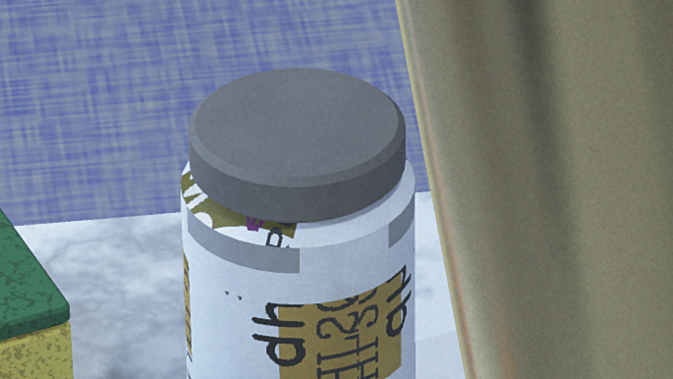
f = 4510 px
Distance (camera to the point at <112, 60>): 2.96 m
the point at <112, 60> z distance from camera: 2.96 m
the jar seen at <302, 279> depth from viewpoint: 1.32 m
